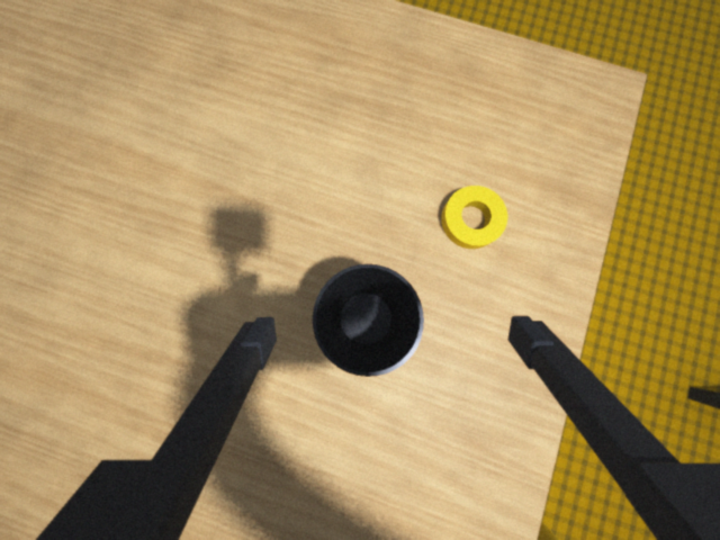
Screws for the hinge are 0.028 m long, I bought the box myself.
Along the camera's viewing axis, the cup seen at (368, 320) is 0.357 m out.
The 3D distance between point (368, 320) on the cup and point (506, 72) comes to 0.341 m.
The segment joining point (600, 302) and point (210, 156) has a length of 1.428 m.
